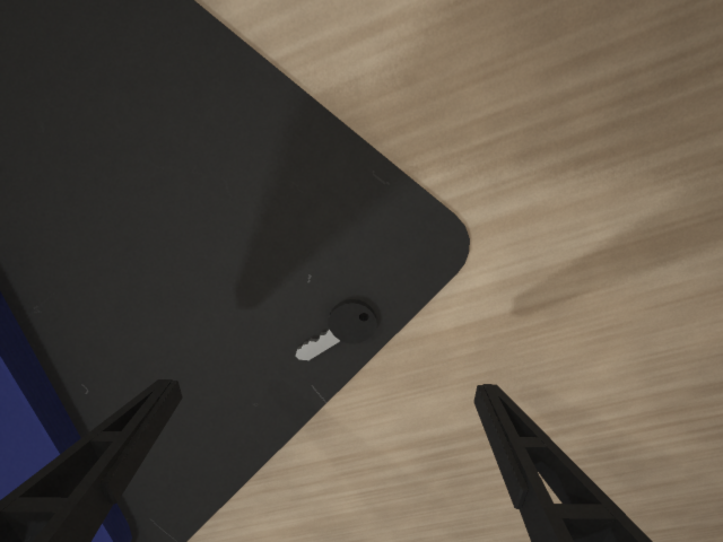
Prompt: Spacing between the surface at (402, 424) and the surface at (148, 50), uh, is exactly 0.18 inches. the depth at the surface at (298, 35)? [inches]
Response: 4 inches

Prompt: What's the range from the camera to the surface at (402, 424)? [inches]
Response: 6.8 inches

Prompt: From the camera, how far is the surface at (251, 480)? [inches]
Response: 7.7 inches

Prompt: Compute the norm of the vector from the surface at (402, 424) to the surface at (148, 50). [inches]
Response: 0.18 inches can't be right. It looks like about 7.1 inches.

